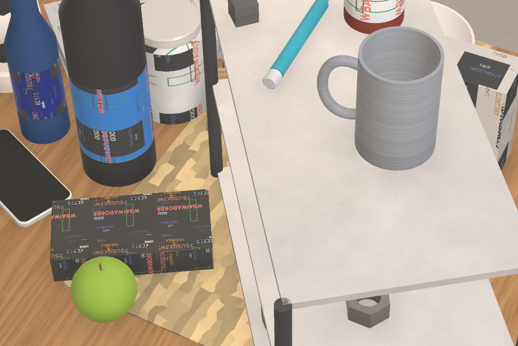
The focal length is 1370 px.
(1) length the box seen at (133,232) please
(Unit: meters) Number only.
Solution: 0.17
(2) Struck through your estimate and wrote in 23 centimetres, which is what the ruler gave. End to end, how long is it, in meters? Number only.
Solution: 0.23
